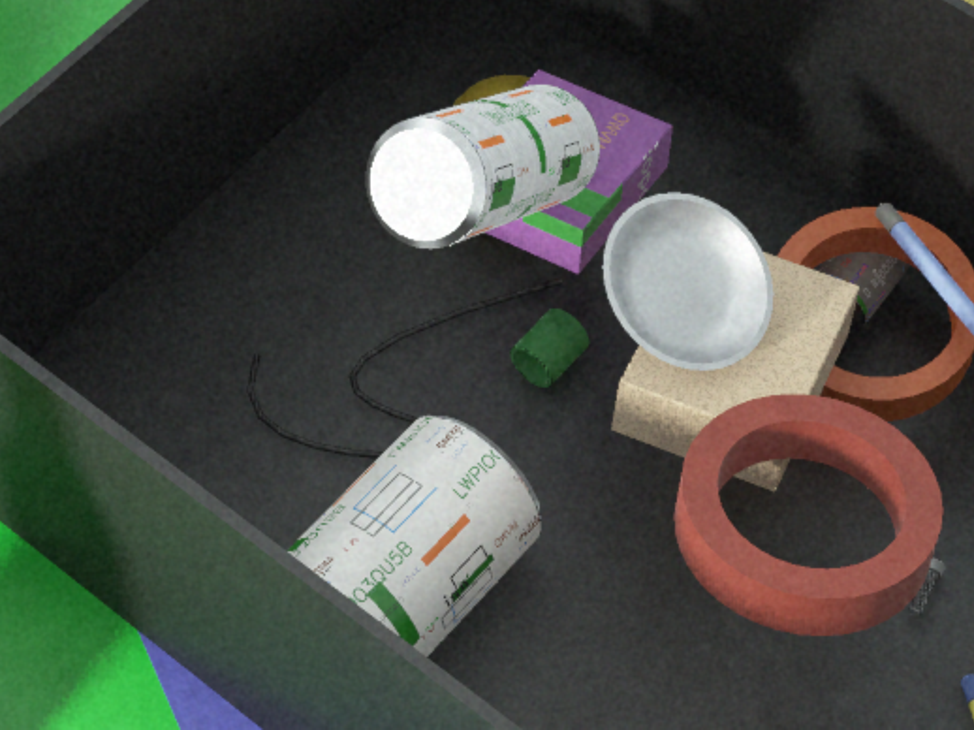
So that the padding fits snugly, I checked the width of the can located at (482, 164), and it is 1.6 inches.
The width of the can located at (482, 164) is 1.6 inches.
